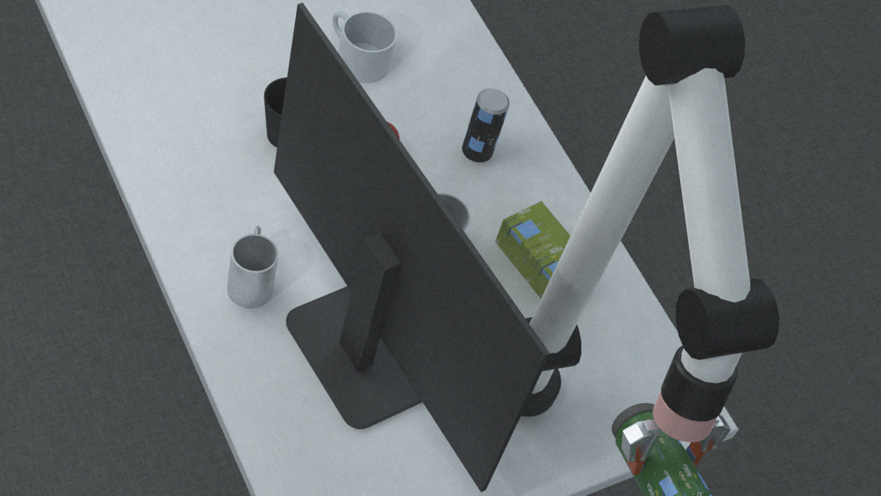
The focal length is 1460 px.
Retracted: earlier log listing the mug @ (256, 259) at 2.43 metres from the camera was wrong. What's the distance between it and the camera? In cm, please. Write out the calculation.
Actual size ≈ 6.6 cm
Endpoints: (230, 264), (275, 269)
Size in pixels = √((275 - 230)² + (269 - 264)²) = 45 px
Distance from the camera = focal length × actual size / size in pixels = 1460 × 6.6 / 45 = 214.1 cm
